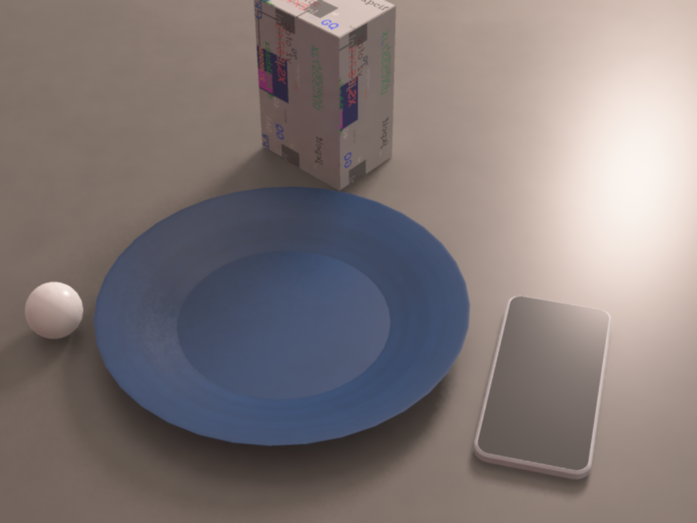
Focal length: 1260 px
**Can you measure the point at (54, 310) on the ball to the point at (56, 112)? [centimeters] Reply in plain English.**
Straight-line distance, the point at (54, 310) on the ball to the point at (56, 112): 29.4 centimetres.

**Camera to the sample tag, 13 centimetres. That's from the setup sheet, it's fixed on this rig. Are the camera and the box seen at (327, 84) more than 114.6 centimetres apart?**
nope

